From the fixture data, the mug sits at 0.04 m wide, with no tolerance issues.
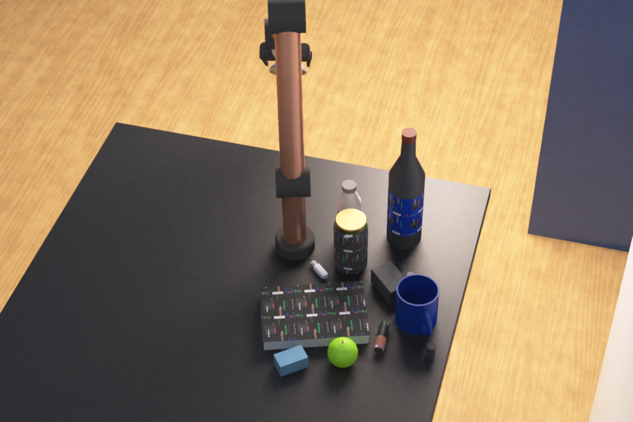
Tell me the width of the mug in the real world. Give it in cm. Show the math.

Real span = 4.0 cm, as given
So the width is 4.0 cm.
